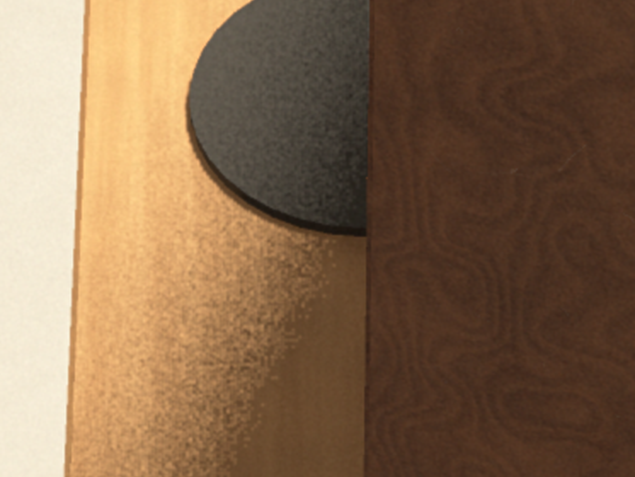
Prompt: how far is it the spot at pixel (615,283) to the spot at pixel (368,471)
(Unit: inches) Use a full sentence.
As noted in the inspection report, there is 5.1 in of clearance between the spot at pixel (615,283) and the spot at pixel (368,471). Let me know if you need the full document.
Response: The direct distance between the spot at pixel (615,283) and the spot at pixel (368,471) works out to 5.1 in.

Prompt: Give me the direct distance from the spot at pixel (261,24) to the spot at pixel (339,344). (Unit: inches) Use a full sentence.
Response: The spot at pixel (261,24) and the spot at pixel (339,344) are 6.1 in apart.

